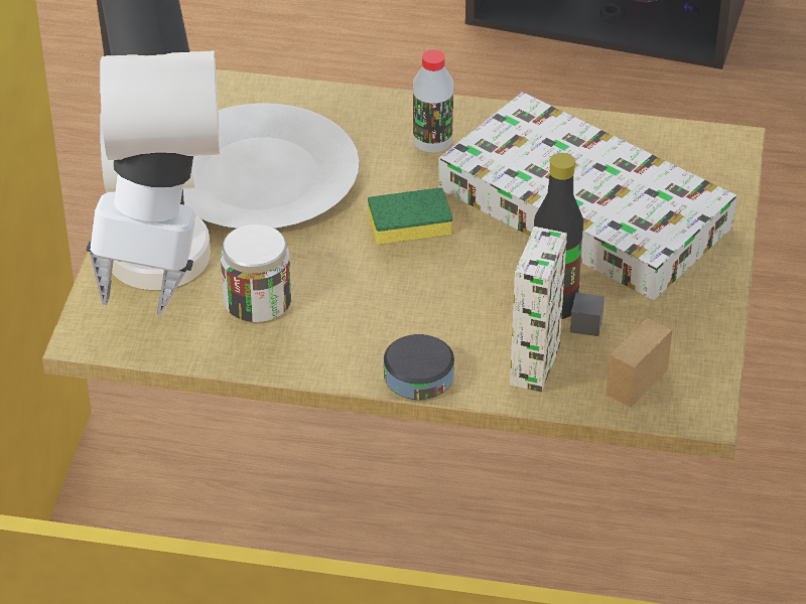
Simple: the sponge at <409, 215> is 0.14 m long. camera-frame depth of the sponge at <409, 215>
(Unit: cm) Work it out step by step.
Real size ≈ 14.0 cm, as given
Edges: (370, 221), (449, 210)
Size in the image = √((449 − 370)² + (221 − 210)²) = 80 px
Focal length ≈ 2260 px
Depth = focal length × real size / size in the image = 2260 × 14.0 / 80 = 395.5 cm
